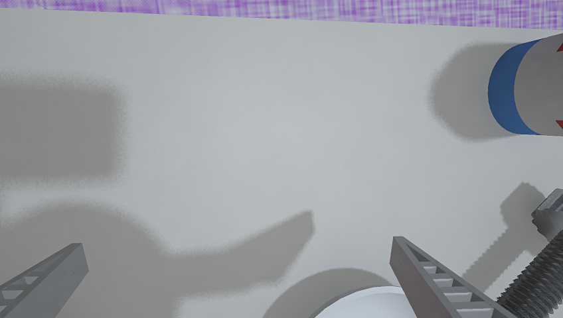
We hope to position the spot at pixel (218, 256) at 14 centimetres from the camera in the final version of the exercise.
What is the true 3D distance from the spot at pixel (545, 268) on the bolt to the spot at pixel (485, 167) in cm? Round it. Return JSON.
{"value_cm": 6}
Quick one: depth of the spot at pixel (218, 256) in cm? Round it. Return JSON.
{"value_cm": 15}
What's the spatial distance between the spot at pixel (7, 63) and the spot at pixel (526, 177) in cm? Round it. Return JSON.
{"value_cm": 25}
